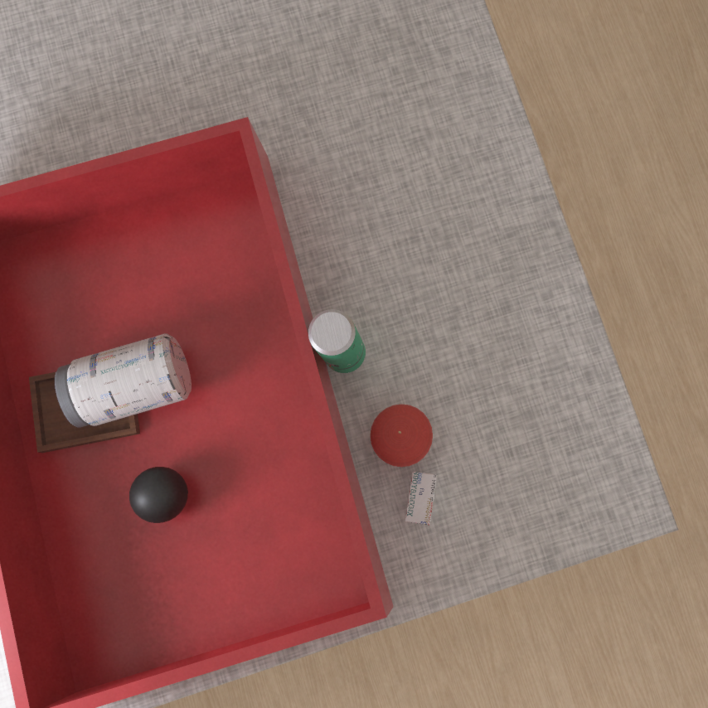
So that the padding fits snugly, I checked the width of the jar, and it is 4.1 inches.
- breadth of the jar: 4.1 inches
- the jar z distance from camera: 52.6 inches
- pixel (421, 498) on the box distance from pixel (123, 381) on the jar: 19 inches
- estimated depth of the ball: 52.5 inches
